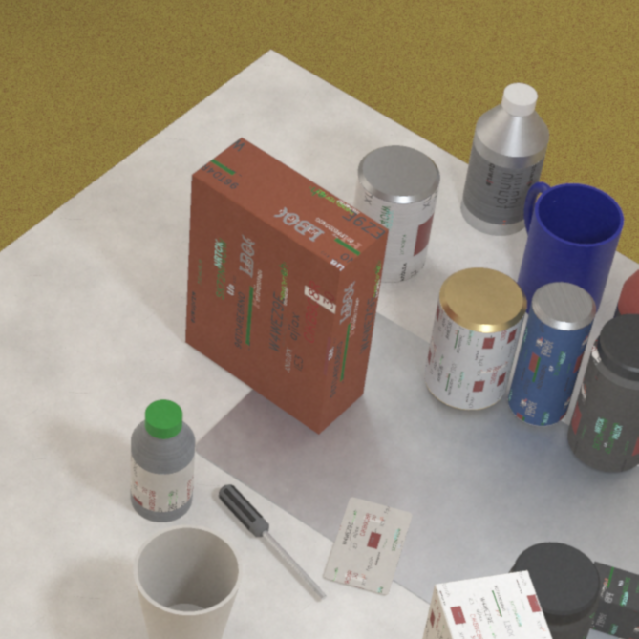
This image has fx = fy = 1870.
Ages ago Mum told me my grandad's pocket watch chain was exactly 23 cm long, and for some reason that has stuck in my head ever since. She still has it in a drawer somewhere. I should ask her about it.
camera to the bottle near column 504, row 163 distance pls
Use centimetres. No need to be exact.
170 cm
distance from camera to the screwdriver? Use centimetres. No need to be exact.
152 cm
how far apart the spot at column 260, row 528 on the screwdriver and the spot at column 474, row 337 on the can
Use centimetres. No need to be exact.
24 cm
